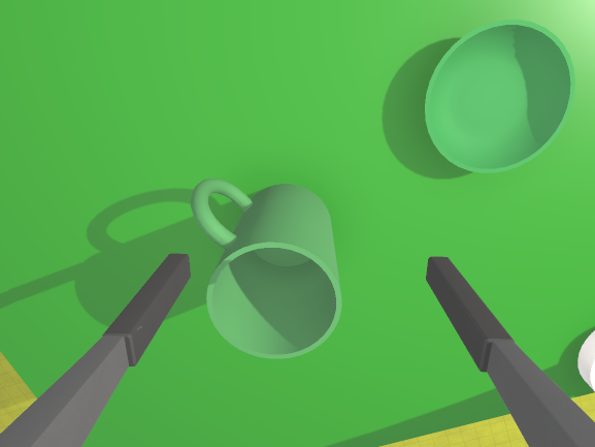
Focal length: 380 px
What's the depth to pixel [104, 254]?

Roughly 32.7 cm from the viewpoint.

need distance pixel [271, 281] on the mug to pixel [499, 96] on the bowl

It comes to 21.3 cm.

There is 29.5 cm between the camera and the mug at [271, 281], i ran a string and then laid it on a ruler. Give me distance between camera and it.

The camera is 29.5 cm from the mug at [271, 281].

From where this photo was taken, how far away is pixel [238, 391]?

It's 37.7 cm away.

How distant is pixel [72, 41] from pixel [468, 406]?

Straight line: 45.9 cm.

